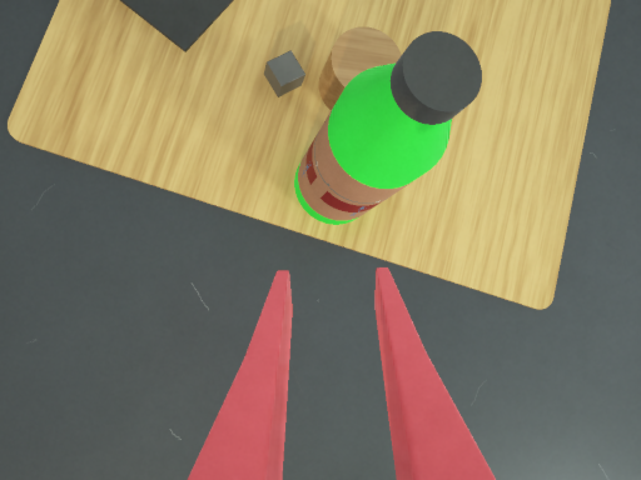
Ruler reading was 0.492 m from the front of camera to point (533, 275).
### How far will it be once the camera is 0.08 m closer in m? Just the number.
0.412

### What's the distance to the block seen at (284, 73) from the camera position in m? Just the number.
0.444

